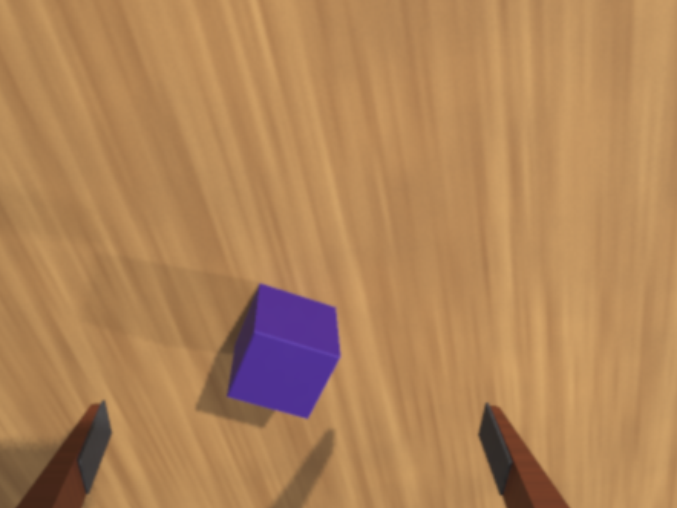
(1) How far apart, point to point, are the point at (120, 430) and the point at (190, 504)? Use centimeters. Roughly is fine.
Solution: 5 cm
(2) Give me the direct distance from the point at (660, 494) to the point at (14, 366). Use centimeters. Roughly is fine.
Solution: 26 cm
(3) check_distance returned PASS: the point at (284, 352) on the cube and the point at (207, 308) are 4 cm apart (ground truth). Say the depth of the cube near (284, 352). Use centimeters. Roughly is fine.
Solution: 17 cm
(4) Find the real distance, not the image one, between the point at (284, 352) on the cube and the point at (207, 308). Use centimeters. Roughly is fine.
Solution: 4 cm
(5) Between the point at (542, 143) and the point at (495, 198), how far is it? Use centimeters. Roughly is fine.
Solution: 2 cm
